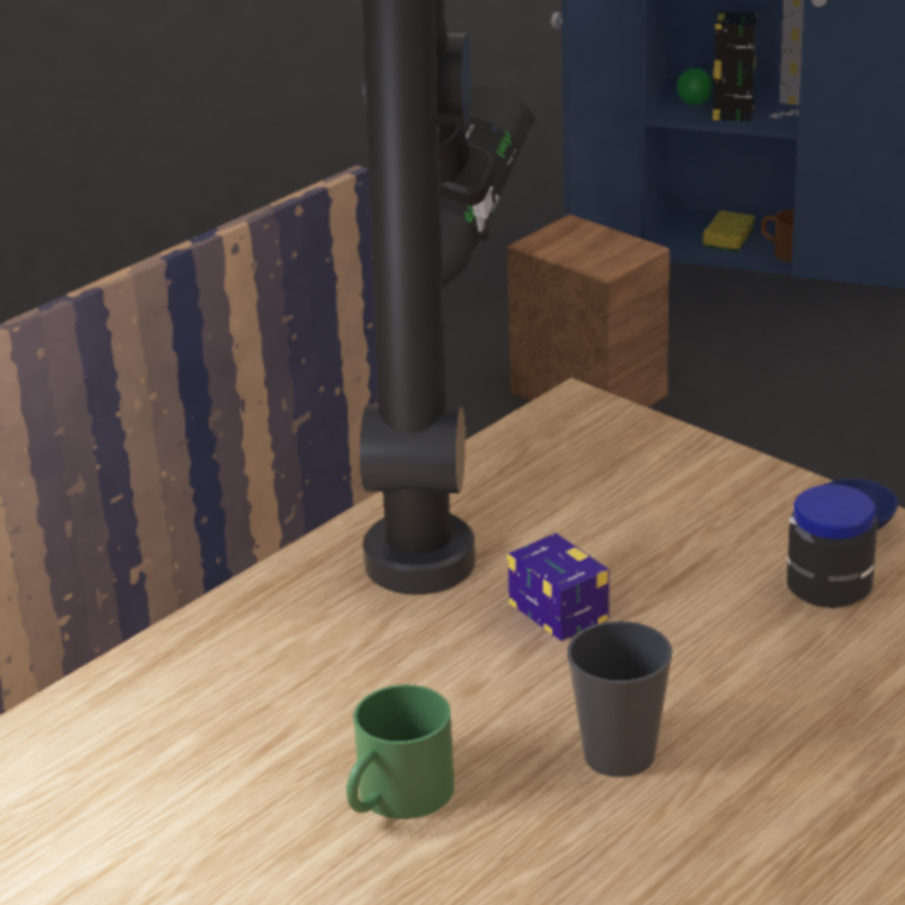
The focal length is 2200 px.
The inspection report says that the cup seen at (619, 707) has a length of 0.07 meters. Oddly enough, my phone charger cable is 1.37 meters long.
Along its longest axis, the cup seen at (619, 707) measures 0.07 meters.
